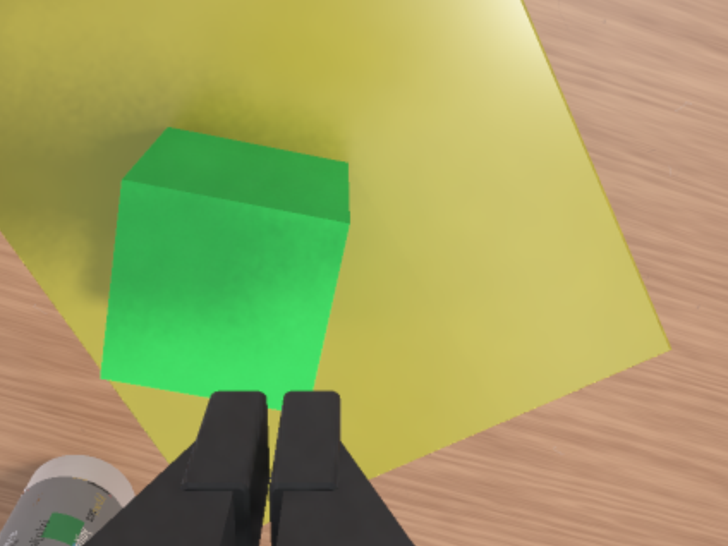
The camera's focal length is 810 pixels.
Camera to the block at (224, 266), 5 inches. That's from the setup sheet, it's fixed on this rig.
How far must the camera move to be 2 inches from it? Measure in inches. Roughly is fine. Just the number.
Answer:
3
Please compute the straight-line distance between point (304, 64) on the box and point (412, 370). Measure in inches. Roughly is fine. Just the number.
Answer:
3
